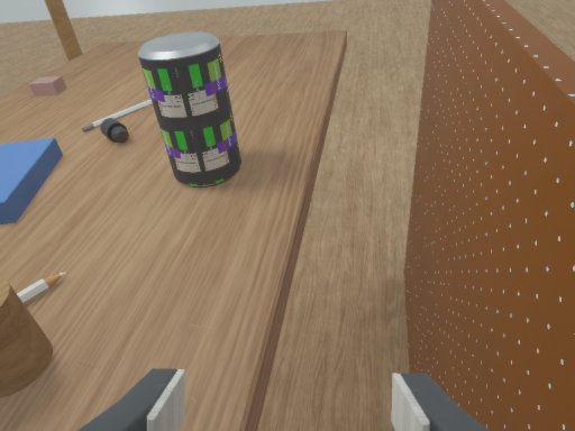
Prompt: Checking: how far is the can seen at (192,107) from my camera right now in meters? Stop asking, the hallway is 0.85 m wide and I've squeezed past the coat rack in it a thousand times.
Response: That's 0.336 m.

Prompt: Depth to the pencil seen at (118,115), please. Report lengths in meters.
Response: Estimated at 0.537 m.

